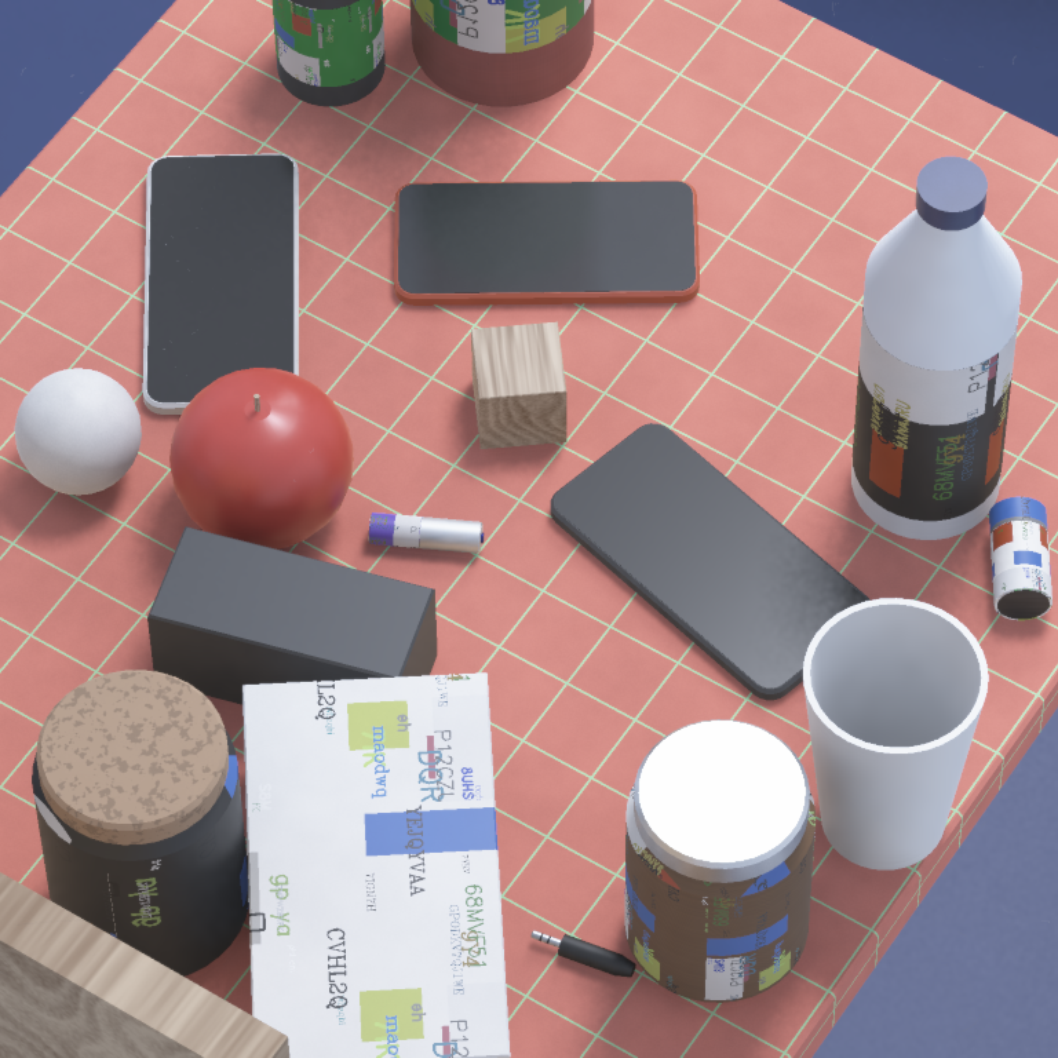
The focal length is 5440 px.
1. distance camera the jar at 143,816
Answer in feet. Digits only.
7.3
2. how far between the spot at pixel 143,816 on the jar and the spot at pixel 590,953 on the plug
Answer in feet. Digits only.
0.7
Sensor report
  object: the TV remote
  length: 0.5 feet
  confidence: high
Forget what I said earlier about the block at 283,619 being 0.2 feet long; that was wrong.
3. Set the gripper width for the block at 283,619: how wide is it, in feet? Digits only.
0.2
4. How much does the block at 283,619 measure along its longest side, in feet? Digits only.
0.4
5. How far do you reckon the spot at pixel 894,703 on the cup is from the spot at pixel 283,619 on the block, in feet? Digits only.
0.9
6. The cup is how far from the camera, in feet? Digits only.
7.7
